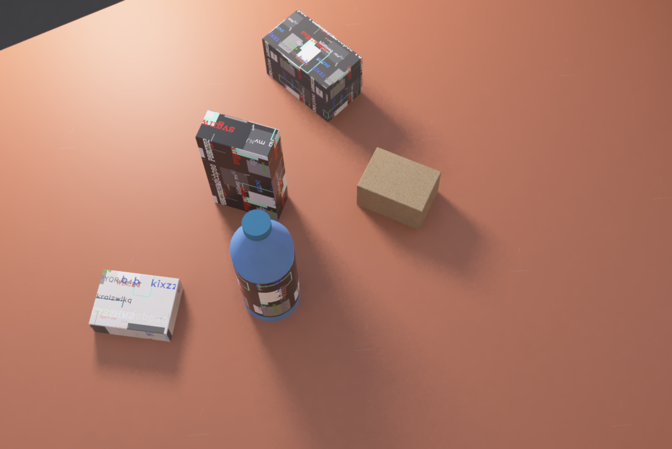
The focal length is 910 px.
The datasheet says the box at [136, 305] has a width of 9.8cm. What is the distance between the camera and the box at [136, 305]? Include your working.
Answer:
Actual size = 9.8 cm, as given
Opposite edges: (95, 299), (177, 310)
Size in the image = sqrt((177 - 95)**2 + (310 - 299)**2) = 83 px
Depth = focal length * actual size / size in the image = 910 * 9.8 / 83 = 107.4 cm
